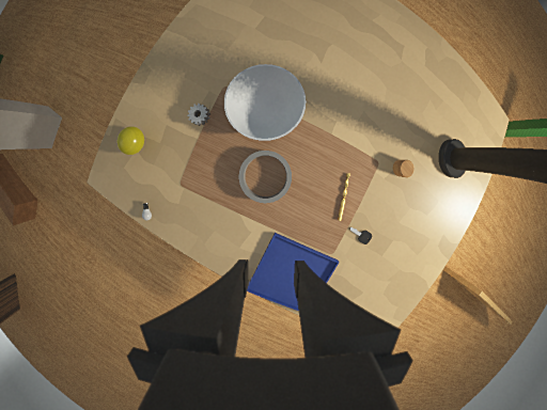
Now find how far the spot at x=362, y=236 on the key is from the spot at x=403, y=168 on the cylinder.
159 mm
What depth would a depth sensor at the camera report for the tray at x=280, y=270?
454 mm
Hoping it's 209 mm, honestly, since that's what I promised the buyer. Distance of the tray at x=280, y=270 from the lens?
454 mm
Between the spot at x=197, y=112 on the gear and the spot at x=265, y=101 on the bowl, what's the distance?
128 mm
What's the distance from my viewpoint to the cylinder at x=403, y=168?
391 mm
